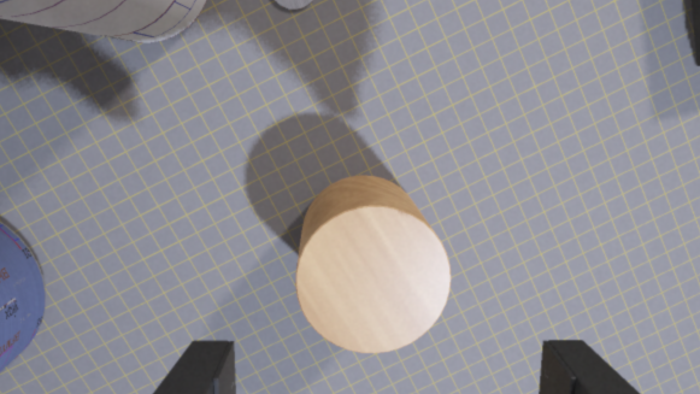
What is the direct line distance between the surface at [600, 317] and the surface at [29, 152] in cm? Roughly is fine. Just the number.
26

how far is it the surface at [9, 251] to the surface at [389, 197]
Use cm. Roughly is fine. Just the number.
15

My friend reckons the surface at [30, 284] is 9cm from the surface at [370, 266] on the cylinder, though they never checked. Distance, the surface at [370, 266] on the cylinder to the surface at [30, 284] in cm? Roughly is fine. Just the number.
14

